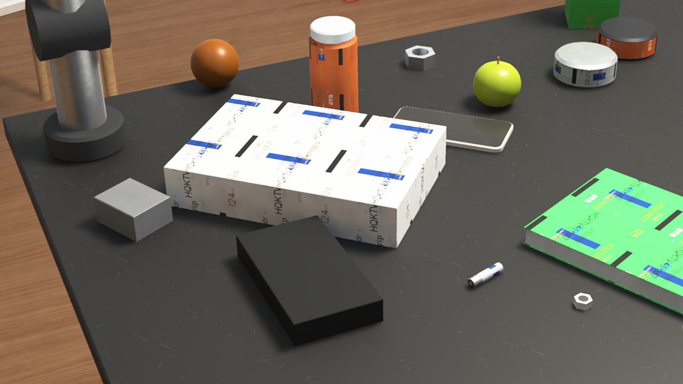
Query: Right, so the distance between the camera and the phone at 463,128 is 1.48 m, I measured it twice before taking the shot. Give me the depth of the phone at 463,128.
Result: 1.48 m.
